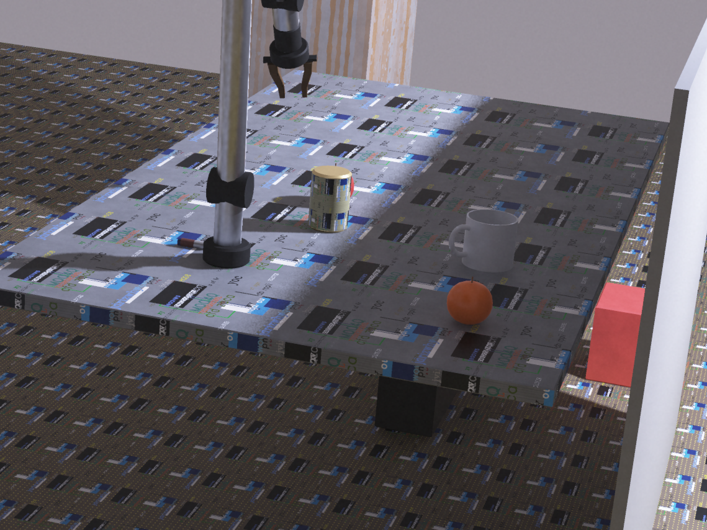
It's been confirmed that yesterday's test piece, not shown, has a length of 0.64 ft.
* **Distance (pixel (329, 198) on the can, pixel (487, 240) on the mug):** 1 ft
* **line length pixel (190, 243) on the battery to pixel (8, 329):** 6 ft
